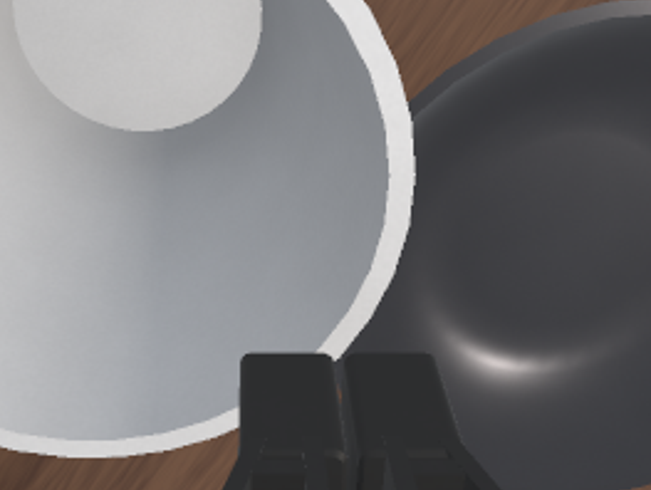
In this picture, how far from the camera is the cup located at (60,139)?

0.166 m

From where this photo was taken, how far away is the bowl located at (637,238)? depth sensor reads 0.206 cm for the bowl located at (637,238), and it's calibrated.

That 0.206 cm doesn't fit this picture. I'd estimate 0.206 m.

